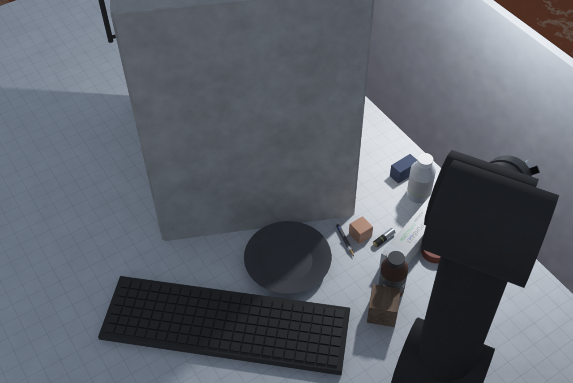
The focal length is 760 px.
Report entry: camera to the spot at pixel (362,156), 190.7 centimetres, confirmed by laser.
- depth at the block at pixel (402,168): 182.6 centimetres
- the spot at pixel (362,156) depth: 190.7 centimetres
